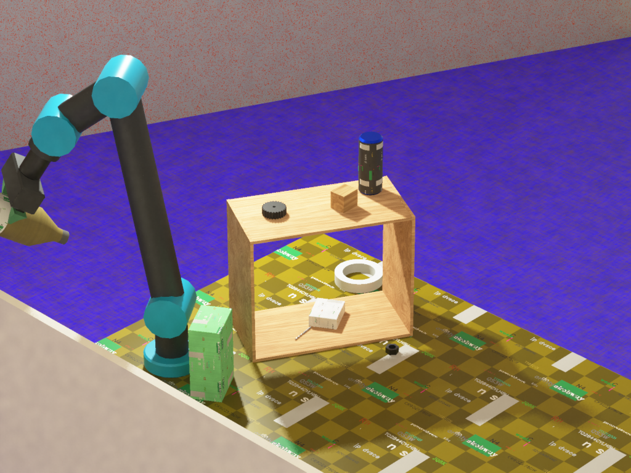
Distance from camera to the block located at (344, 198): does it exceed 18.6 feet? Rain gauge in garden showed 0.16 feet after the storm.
no
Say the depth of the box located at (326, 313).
16.6 feet, roughly.
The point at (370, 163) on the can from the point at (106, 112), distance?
Somewhere around 2.1 feet.
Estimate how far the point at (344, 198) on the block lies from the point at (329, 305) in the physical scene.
About 1 foot apart.
